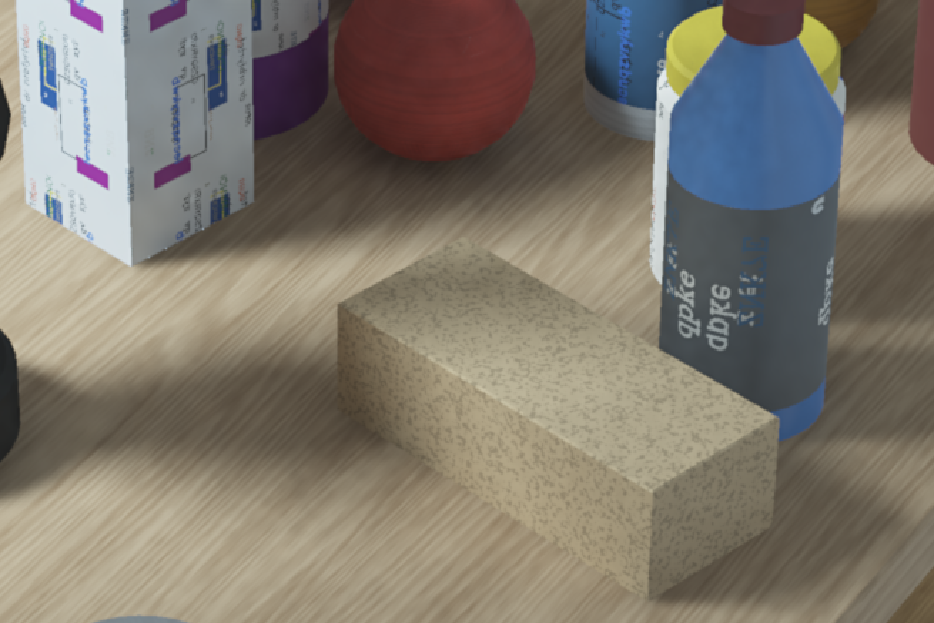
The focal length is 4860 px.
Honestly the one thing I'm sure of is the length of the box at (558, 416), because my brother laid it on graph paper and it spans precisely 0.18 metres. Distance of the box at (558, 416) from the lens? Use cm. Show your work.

Actual size = 18.0 cm (from the question)
Endpoints: (355, 295), (755, 535)
Apparent size = sqrt((755 - 355)^2 + (535 - 295)^2) = 466 px
Distance from the camera = focal length * actual size / apparent size = 4860 * 18.0 / 466 = 187.7 cm
